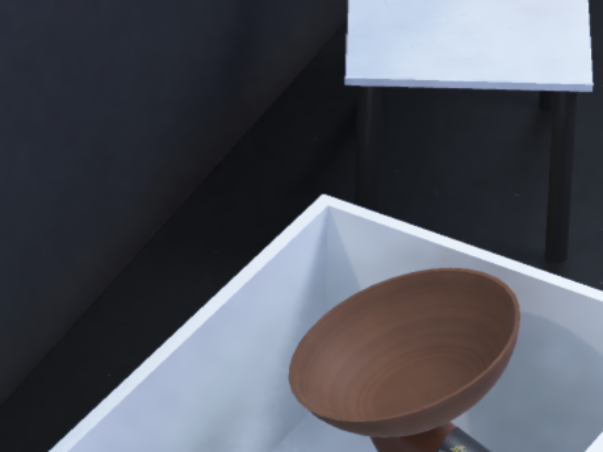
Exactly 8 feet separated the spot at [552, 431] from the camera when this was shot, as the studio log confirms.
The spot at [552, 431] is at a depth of 8 feet.
